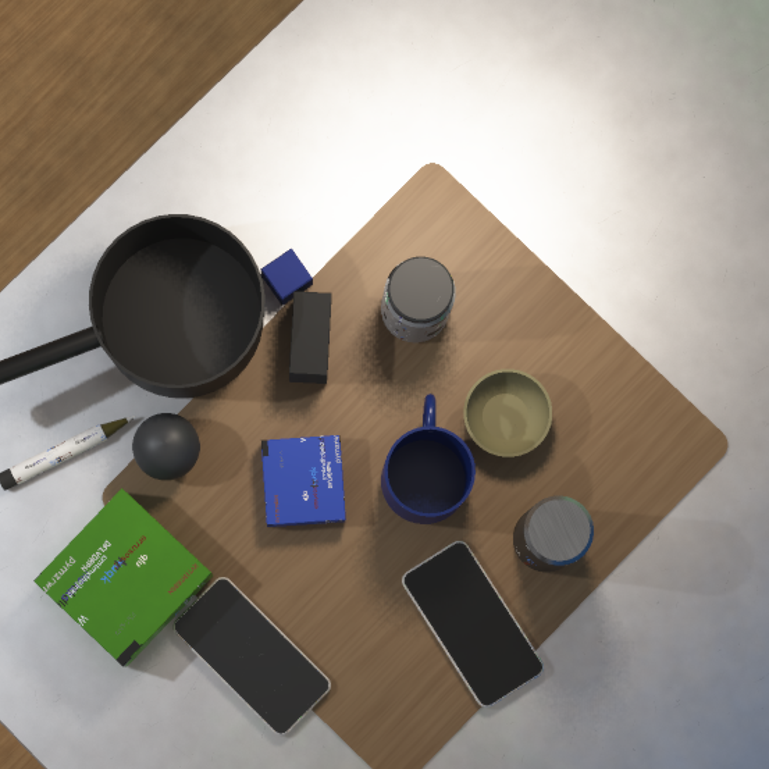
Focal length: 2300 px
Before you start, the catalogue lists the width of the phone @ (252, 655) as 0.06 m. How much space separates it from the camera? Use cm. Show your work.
Real span = 6.0 cm (as stated)
Edge pixels: (225, 683), (278, 630)
Span in pixels = sqrt((278 - 225)^2 + (683 - 630)^2) = 75 px
Depth = focal length * real span / span in pixels = 2300 * 6.0 / 75 = 184.0 cm
